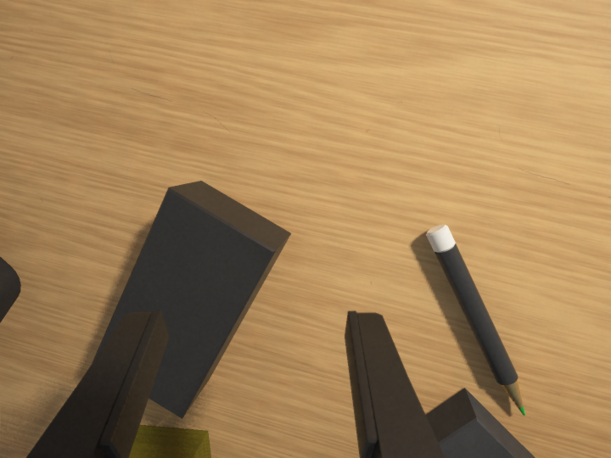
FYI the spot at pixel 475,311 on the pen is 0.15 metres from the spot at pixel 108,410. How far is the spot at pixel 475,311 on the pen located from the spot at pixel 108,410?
0.15 metres
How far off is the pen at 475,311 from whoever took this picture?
0.168 metres
